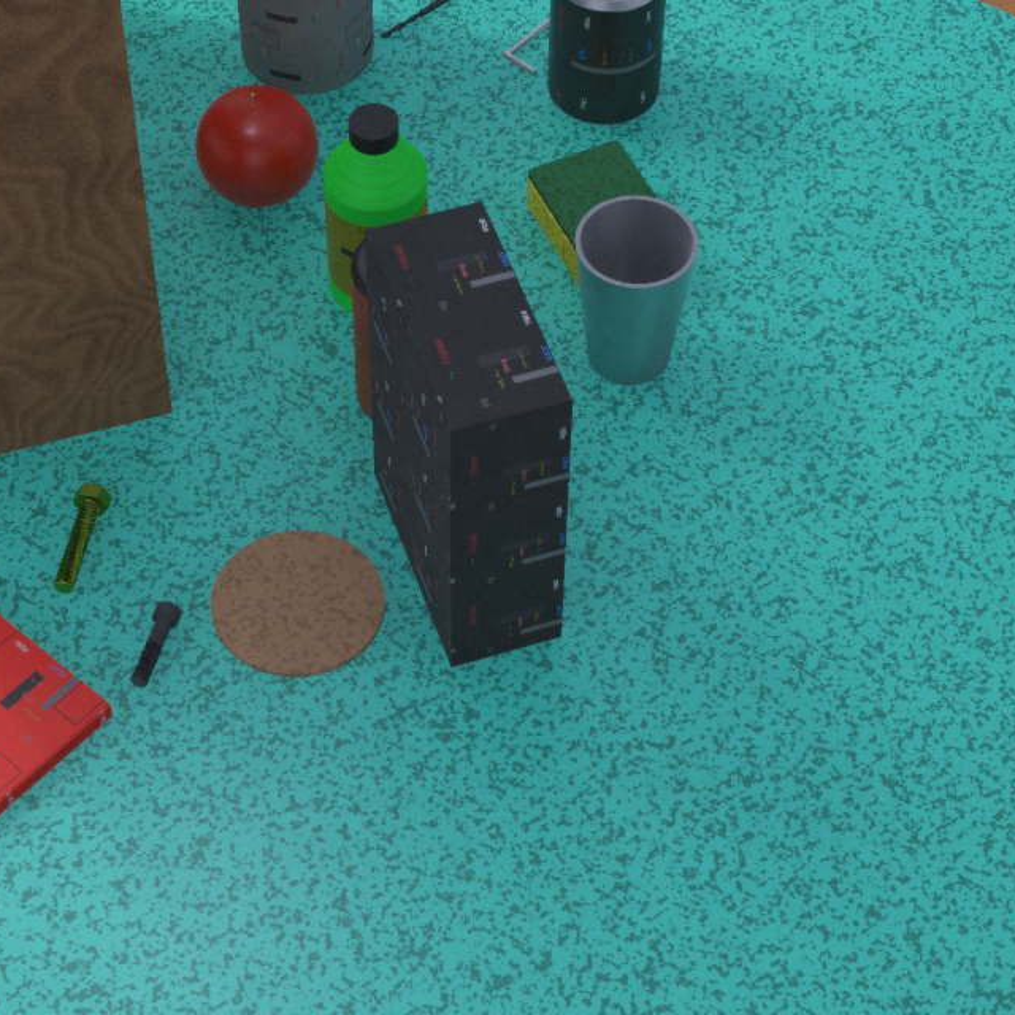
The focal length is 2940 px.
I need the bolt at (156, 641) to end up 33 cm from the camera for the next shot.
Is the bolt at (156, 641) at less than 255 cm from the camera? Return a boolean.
true
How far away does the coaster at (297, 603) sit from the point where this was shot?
The depth is 170 cm.
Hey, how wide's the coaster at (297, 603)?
Maybe 10 cm.
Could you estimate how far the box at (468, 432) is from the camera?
150 cm, roughly.
